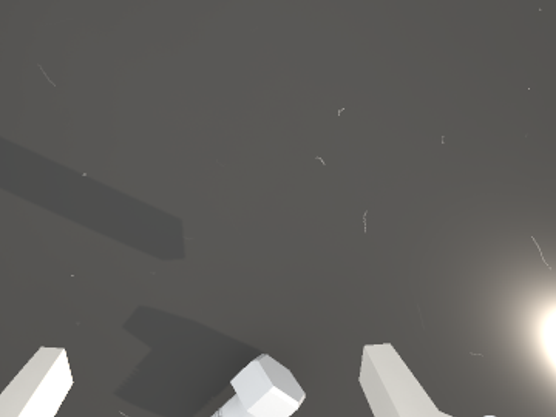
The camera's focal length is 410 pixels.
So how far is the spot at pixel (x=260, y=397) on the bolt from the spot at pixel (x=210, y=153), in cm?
8.7 cm

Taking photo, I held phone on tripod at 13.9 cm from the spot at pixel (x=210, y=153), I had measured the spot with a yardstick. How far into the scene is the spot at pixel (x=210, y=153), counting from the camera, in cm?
13.9 cm

